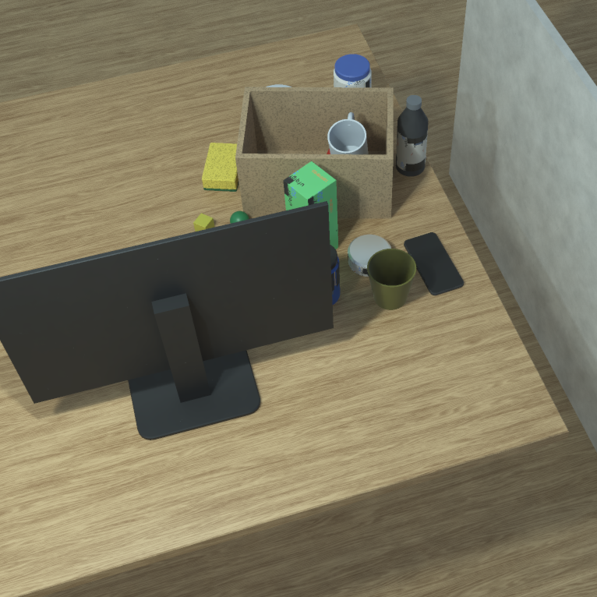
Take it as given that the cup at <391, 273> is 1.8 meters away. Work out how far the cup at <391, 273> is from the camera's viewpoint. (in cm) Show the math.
Distance from the camera ≈ 180.0 cm, as given
There's nothing to calculate: the depth is 180.0 cm.
